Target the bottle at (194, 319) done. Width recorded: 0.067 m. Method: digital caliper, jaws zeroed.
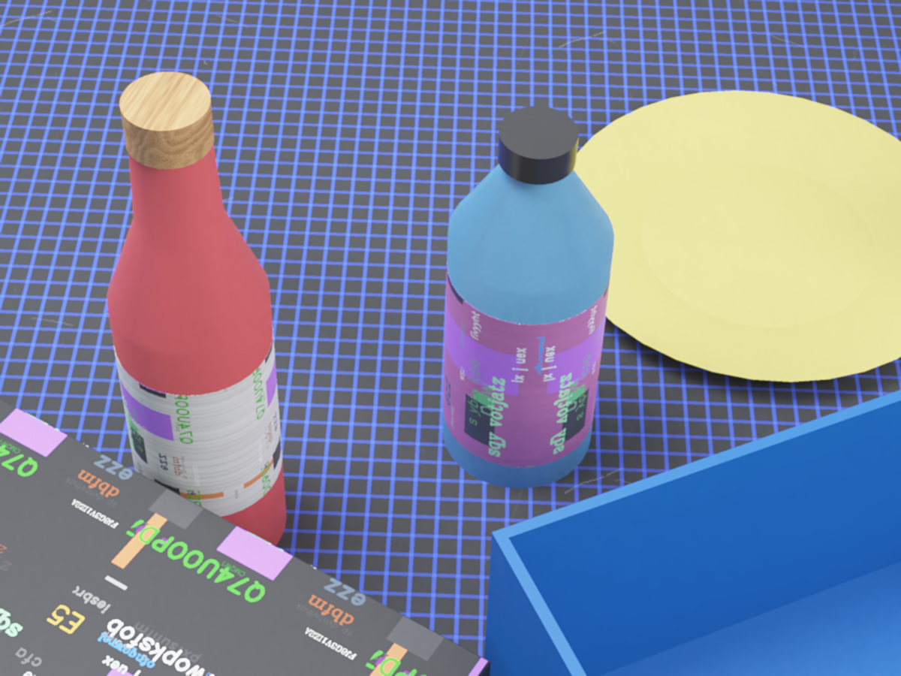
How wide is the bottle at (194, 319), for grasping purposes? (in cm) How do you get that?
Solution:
Real size = 6.7 cm, as given
Answer: 6.7 cm
